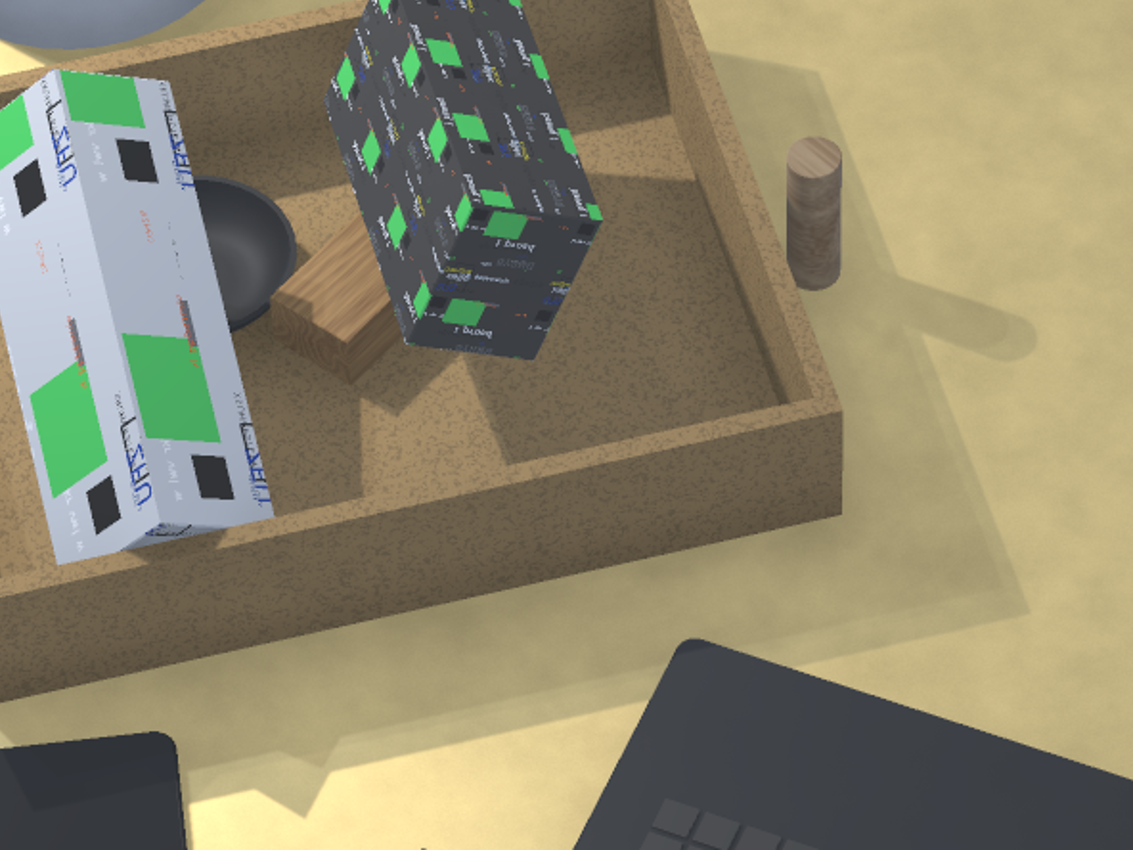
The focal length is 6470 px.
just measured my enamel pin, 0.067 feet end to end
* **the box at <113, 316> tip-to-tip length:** 0.7 feet
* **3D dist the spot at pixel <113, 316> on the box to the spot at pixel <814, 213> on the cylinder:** 1.1 feet
